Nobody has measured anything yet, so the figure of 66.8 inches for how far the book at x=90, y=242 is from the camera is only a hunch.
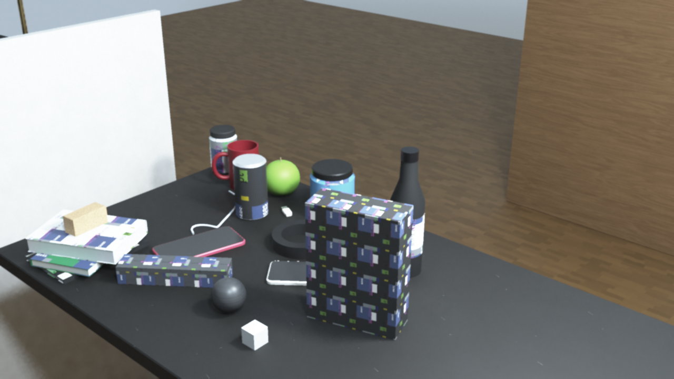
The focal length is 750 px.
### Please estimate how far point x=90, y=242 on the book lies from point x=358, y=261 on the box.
Straight line: 20 inches.

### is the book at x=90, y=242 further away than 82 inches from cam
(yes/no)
No

